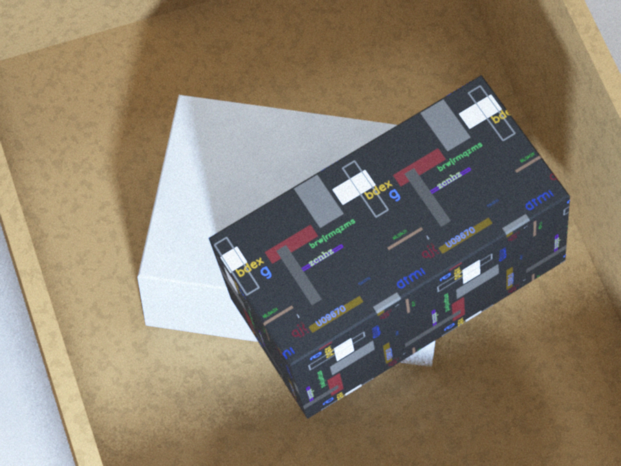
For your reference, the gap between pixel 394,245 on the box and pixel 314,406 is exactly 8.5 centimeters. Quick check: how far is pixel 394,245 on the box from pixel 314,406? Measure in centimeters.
8.5 centimeters
